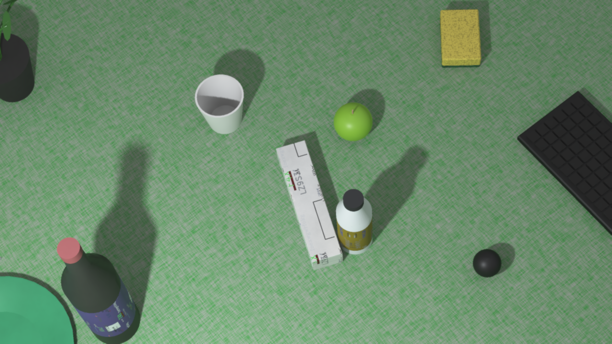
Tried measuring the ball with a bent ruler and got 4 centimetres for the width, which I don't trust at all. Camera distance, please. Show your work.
True span ~ 4.2 cm
Edges: (473, 263), (501, 263)
Span in pixels = 501 - 473 = 28 px
Focal length ~ 1180 px
Depth = focal length * true span / span in pixels = 1180 * 4.2 / 28 = 177.0 cm
